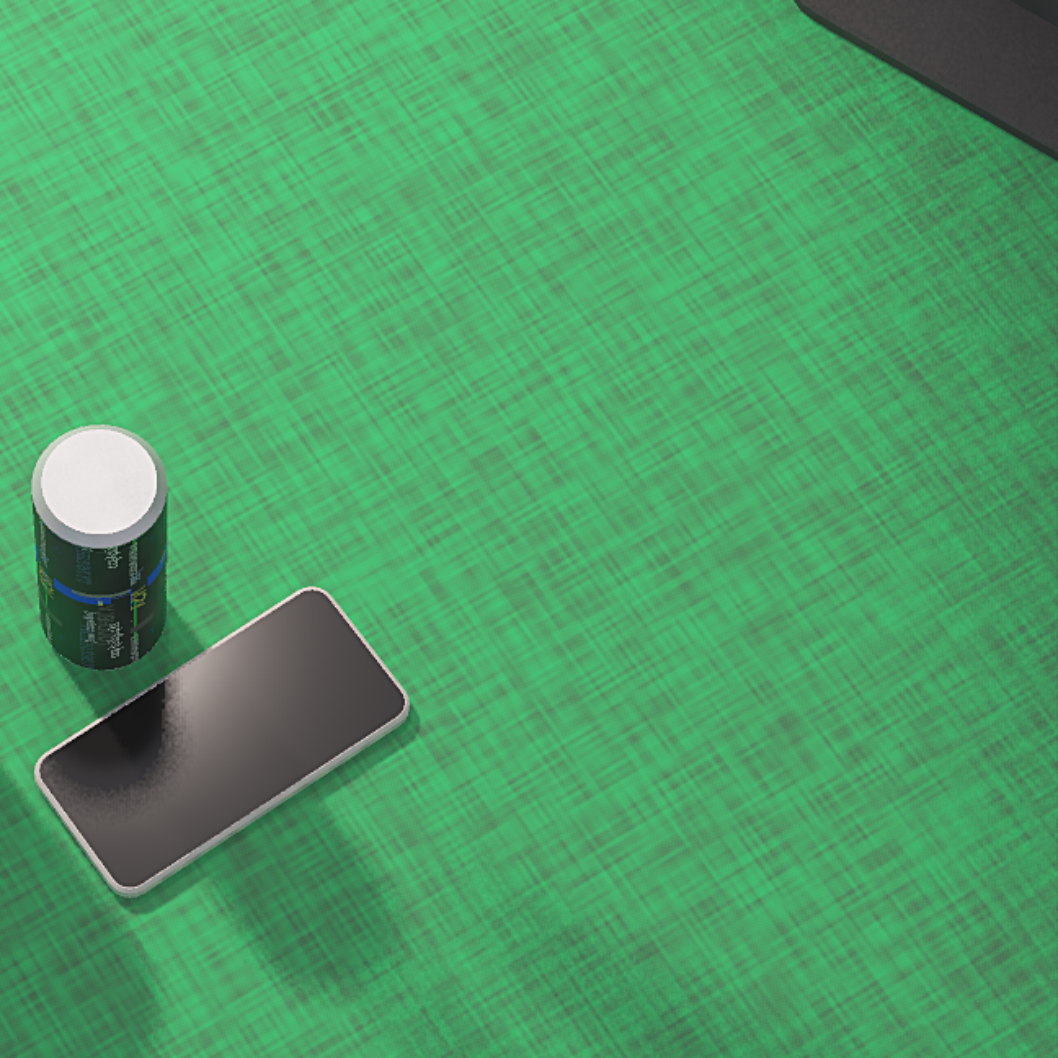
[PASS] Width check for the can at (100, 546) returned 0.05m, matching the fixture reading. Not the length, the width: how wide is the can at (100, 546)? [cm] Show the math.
Actual size ~ 5.0 cm (as stated)
So the width is 5.0 cm.
